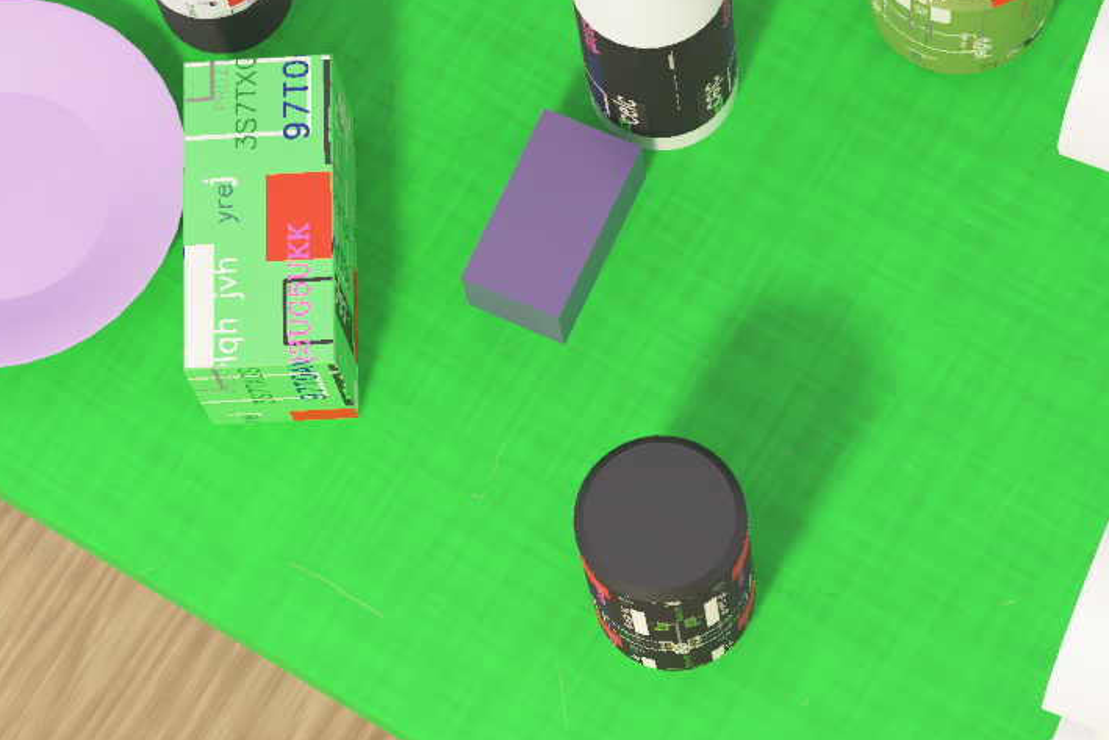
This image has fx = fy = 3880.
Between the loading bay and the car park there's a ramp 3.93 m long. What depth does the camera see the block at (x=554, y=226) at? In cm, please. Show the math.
Physical size ≈ 8.7 cm
Endpoints: (508, 319), (600, 131)
Apparent size = √((600 − 508)² + (319 − 131)²) = 209 px
Depth = focal length × physical size / apparent size = 3880 × 8.7 / 209 = 161.5 cm
